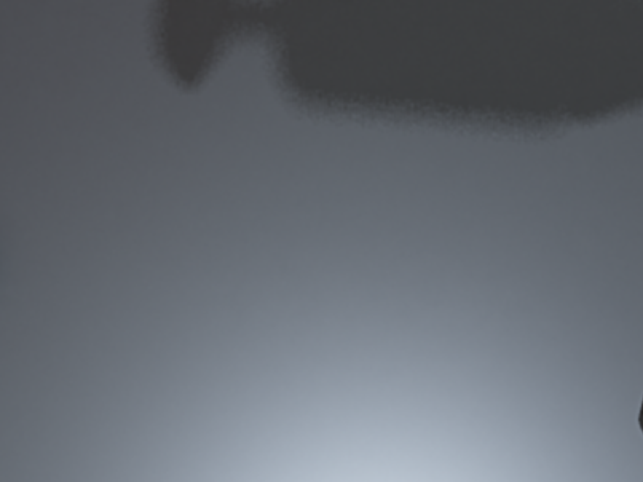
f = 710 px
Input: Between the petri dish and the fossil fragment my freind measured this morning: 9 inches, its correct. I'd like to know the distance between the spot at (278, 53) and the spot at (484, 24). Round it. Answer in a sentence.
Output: A straight line from the spot at (278, 53) to the spot at (484, 24) would be 3 inches long.
